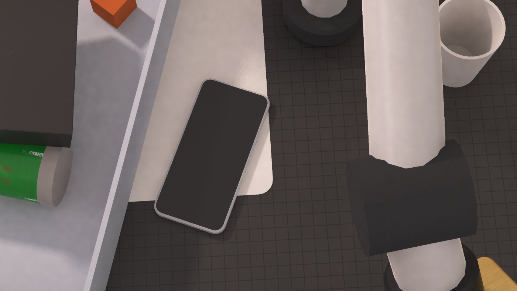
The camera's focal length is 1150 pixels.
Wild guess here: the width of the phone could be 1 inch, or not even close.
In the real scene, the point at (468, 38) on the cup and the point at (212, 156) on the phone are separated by 11.3 inches, point to point.
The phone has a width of 2.9 inches.
